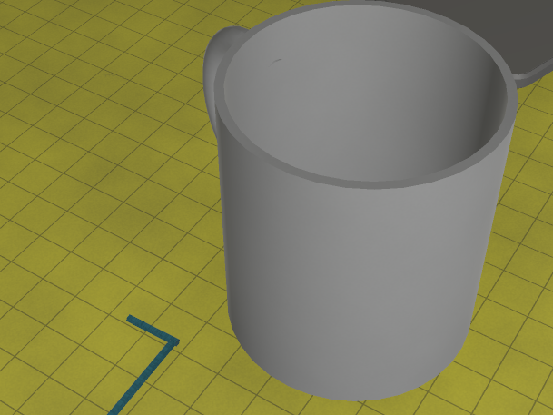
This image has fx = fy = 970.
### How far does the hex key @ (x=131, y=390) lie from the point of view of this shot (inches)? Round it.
~13 in

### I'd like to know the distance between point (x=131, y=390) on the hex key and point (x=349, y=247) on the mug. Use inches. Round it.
~4 in

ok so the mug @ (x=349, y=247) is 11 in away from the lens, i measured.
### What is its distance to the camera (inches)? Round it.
11 in

